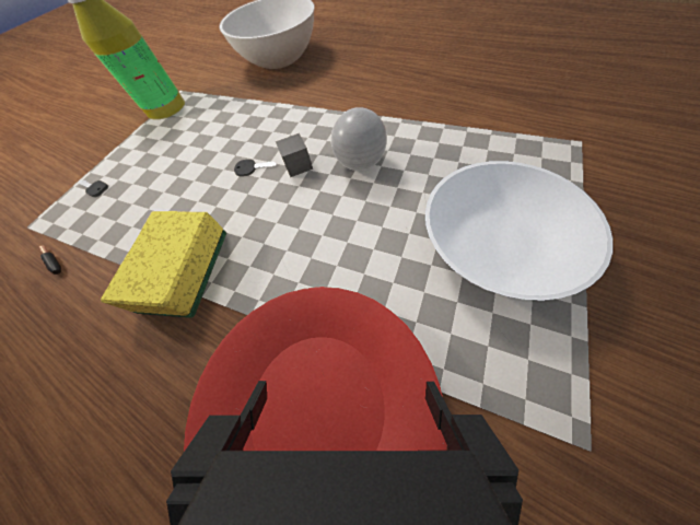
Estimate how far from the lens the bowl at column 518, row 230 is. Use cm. Approximately 21.1 centimetres
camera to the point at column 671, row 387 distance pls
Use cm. Approximately 15.5 centimetres
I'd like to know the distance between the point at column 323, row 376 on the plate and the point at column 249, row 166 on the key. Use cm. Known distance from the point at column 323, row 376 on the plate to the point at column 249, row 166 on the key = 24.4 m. It looks closer to 24.4 centimetres, so I'd double-check that 24.4 m.
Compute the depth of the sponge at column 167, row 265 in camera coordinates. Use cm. Approximately 19.6 centimetres
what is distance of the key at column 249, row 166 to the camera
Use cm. Approximately 28.7 centimetres
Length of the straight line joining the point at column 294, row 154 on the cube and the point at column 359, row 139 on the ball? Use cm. Approximately 7.3 centimetres
